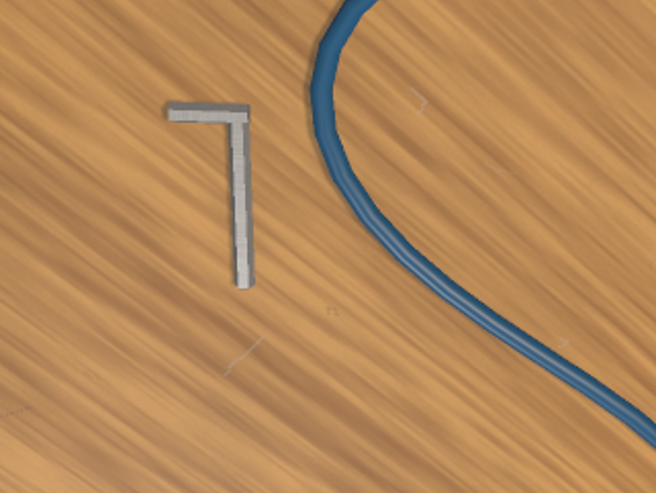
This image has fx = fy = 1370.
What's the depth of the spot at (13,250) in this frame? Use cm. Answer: ~39 cm
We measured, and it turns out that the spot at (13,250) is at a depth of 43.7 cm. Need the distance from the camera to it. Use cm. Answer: 43.7 cm
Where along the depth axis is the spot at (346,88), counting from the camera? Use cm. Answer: ~40.3 cm
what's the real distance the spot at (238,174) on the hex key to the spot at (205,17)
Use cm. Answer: ~4.7 cm
